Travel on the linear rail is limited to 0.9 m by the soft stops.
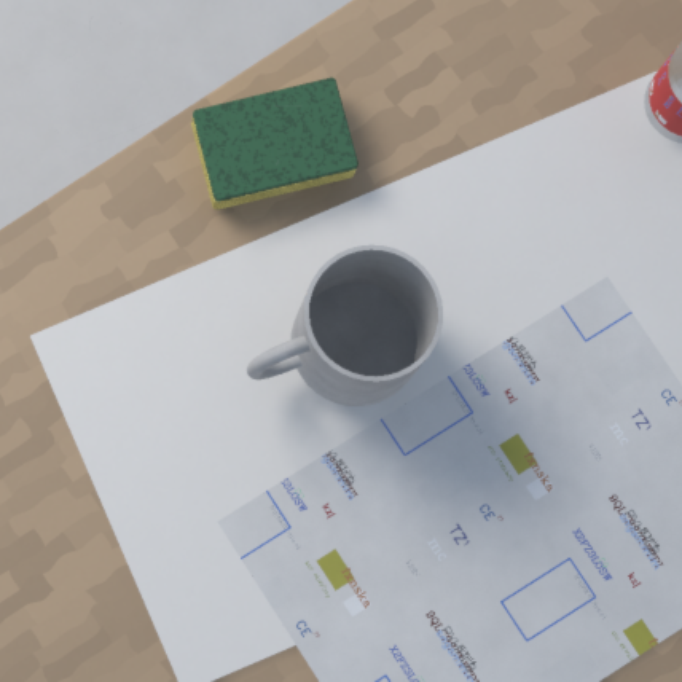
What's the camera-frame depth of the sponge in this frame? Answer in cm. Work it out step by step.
Physical size ~ 9.6 cm
Edge pixels: (201, 160), (347, 126)
Apparent size = sqrt((347 - 201)**2 + (160 - 126)**2) = 150 px
Focal length ~ 2500 px
Depth = focal length * physical size / apparent size = 2500 * 9.6 / 150 = 160.0 cm
